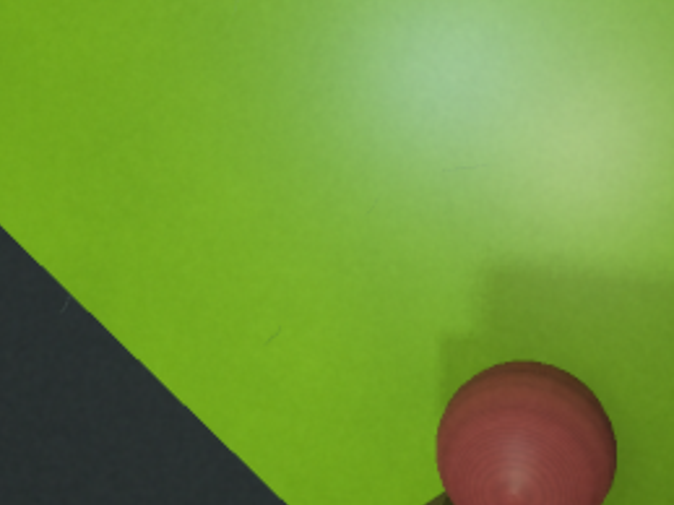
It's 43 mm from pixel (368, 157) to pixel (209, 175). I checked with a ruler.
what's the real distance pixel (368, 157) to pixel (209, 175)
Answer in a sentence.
Taking depth into account, pixel (368, 157) and pixel (209, 175) are 43 mm apart.

